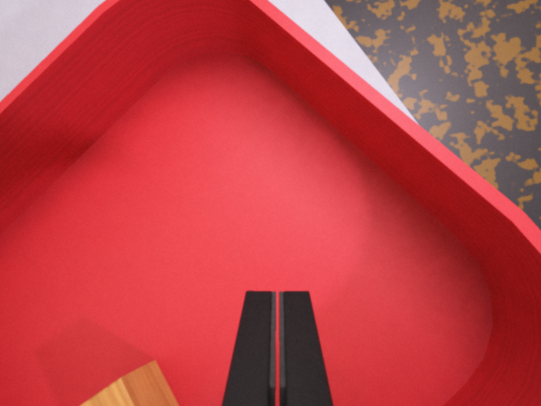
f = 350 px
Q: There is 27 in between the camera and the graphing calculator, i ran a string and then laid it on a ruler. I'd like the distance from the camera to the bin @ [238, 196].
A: 8 in
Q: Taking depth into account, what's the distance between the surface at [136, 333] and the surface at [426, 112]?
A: 8 in
